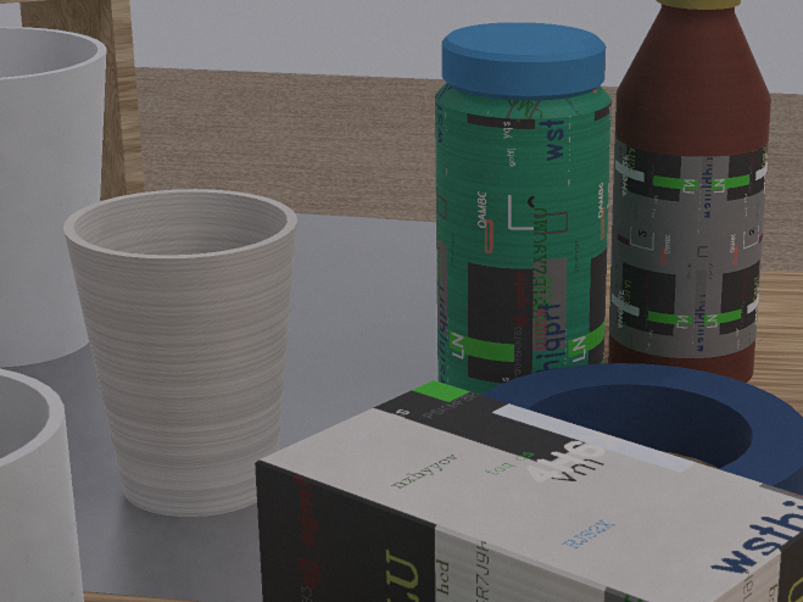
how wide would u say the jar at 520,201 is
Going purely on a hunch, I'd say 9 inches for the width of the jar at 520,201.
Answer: approx. 2 inches
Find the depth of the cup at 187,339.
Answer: approx. 22 inches
